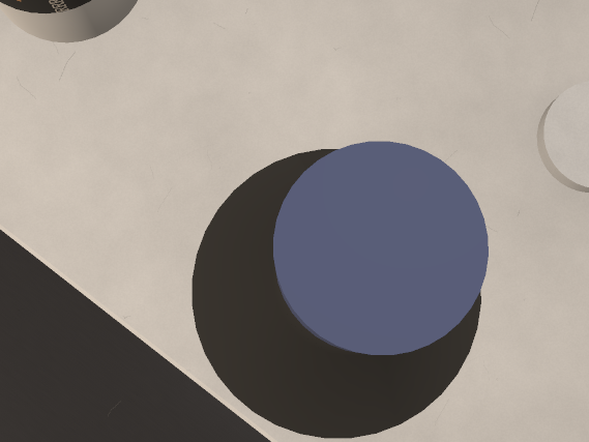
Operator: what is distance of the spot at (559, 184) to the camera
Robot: The spot at (559, 184) sits 0.436 m from the camera.
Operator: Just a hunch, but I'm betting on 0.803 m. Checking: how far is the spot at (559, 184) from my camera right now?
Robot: The depth at the spot at (559, 184) is 0.436 m.
